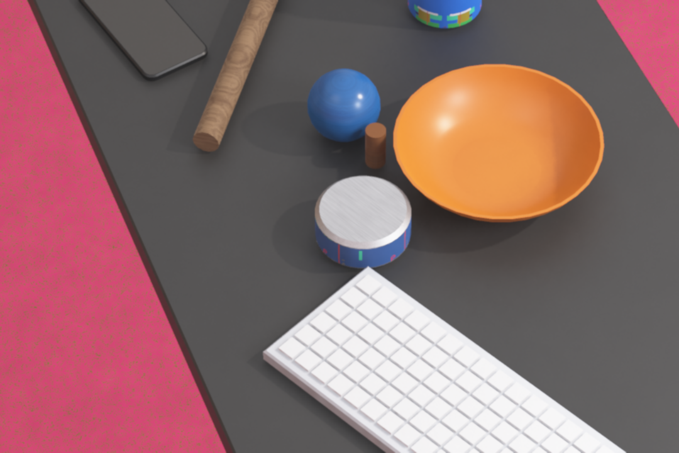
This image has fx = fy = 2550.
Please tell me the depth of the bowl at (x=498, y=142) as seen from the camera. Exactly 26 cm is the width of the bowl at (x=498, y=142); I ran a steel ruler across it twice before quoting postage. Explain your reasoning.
True size ≈ 26.0 cm (from the question)
Opposite edges: (393, 143), (603, 143)
Size in pixels = 603 - 393 = 210 px
Depth = focal length × true size / size in pixels = 2550 × 26.0 / 210 = 315.7 cm
